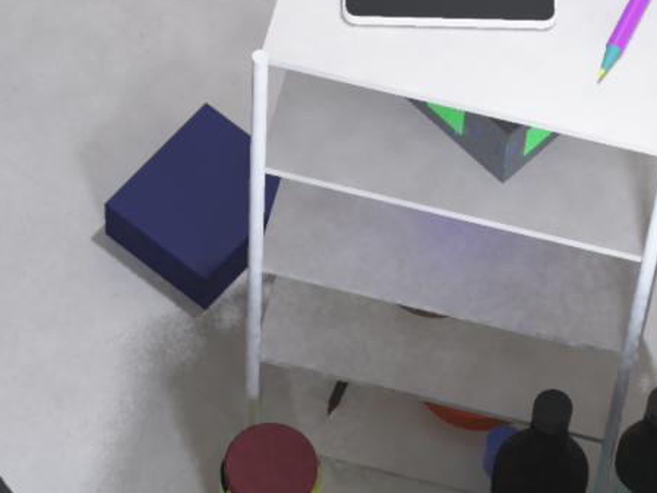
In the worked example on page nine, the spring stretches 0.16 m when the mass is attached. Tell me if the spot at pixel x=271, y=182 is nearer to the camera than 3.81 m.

yep

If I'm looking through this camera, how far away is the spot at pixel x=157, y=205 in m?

3.27 m

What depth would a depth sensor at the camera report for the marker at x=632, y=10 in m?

2.69 m

